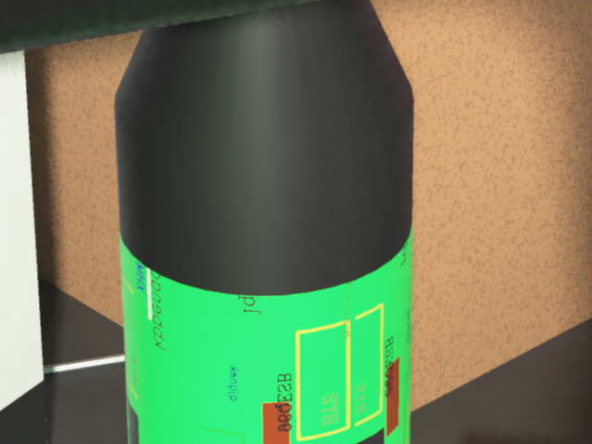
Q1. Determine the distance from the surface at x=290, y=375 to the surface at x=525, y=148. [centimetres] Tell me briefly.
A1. Roughly 22.8cm.

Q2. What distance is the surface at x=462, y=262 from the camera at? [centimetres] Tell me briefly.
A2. Maybe 93.4cm.

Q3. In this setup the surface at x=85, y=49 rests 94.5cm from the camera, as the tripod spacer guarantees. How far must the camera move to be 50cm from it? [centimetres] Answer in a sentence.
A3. That comes to 44.5cm.

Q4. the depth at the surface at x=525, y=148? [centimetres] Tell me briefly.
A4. 92.9cm.

